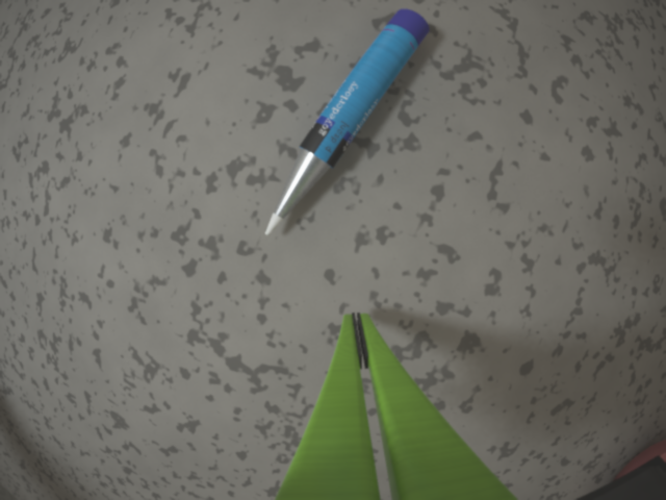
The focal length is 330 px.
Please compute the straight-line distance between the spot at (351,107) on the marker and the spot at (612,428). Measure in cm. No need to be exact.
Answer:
30cm
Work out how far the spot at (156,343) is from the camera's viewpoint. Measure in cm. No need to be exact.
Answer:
18cm
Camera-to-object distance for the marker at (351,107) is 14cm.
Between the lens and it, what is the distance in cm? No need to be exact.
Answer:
14cm
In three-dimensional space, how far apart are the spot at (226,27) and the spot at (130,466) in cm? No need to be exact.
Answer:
33cm
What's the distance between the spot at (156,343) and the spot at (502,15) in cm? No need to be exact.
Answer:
29cm
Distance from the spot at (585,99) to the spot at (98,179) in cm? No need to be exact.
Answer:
30cm
